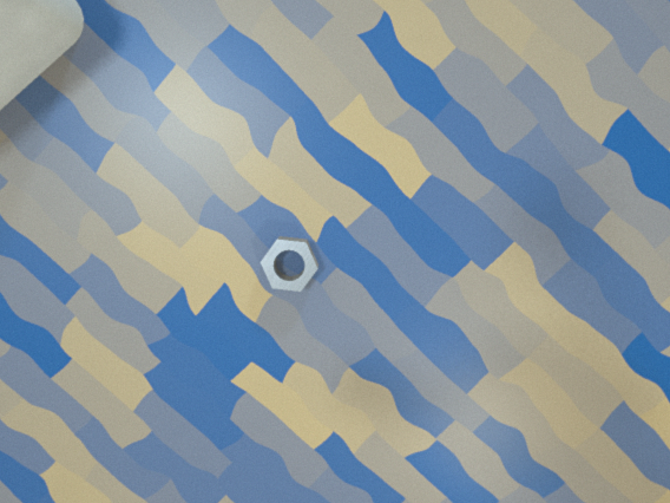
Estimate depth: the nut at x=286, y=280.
31 cm

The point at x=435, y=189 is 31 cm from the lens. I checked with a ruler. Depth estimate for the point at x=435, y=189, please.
31 cm

